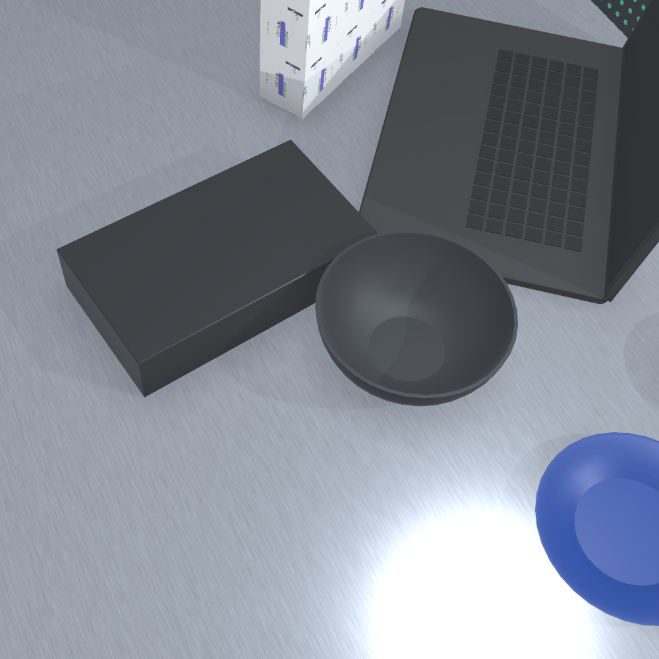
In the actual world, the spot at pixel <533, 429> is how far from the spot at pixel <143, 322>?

Approximately 33.6 cm

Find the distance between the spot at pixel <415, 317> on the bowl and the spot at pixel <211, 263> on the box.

Approximately 18.8 cm

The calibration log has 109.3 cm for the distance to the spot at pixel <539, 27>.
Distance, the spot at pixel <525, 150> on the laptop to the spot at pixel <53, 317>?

Approximately 49.1 cm

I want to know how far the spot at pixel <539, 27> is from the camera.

109.3 cm

